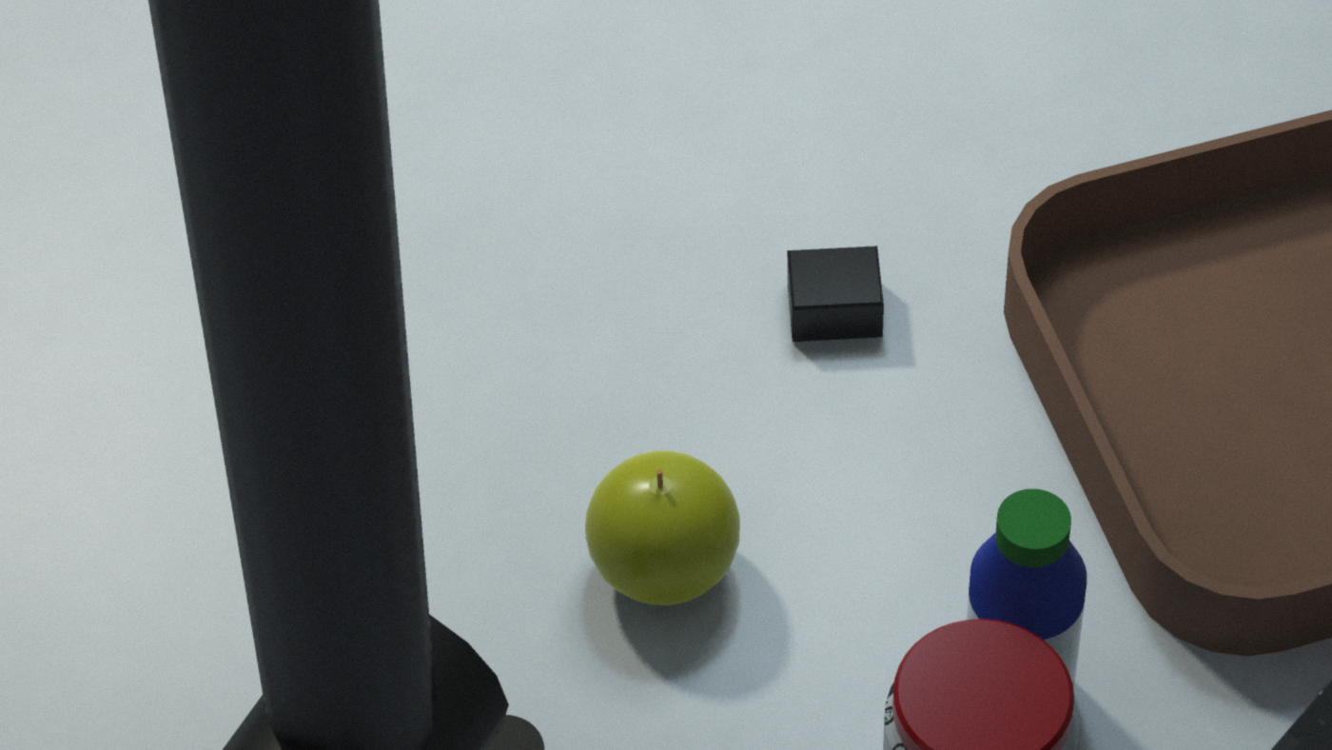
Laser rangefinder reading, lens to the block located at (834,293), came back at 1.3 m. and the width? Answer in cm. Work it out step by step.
Distance ≈ 130.0 cm (your figure)
Edge pixels: (788, 296), (881, 291)
Span in the image = sqrt((881 - 788)^2 + (296 - 291)^2) = 93 px
Focal length ≈ 3220 px
Real span = distance * span in the image / focal length = 130.0 * 93 / 3220 = 3.8 cm
